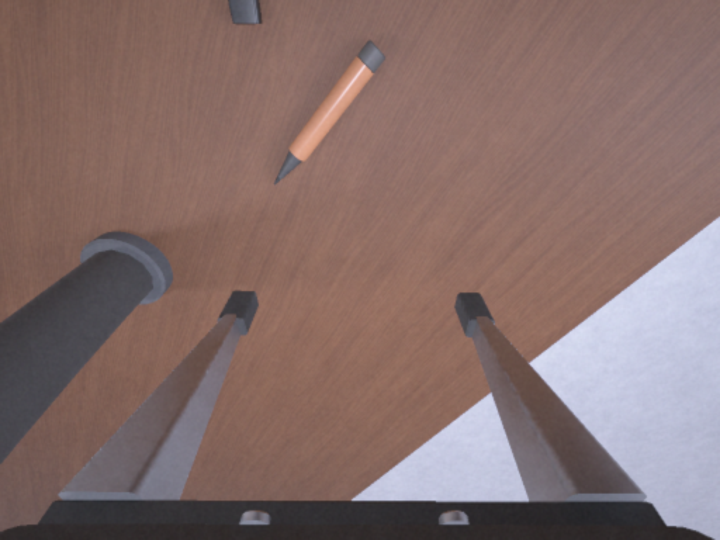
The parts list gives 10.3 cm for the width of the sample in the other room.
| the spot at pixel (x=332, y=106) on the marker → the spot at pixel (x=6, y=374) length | 29.9 cm |
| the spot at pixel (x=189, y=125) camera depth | 28.5 cm |
